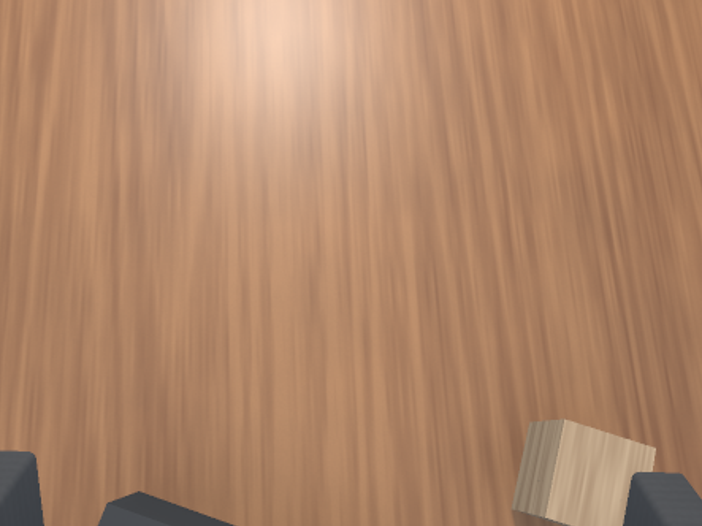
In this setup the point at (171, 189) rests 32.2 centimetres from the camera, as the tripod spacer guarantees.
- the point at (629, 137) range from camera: 35.8 centimetres
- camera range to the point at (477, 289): 32.8 centimetres
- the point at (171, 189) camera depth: 32.2 centimetres
